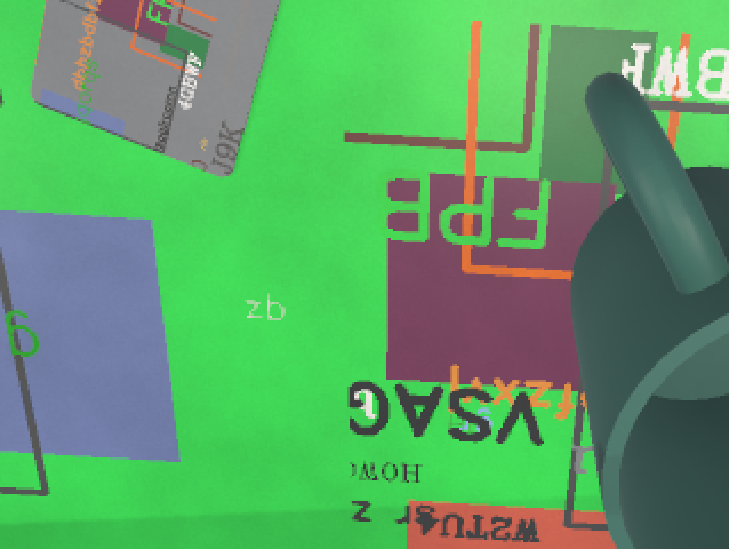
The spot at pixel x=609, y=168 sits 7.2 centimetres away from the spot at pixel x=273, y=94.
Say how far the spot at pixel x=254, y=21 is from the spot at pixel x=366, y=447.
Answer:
Approximately 10 centimetres
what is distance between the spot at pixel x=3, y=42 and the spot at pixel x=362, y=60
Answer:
Approximately 7.3 centimetres
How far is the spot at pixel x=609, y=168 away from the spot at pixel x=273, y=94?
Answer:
7.2 centimetres
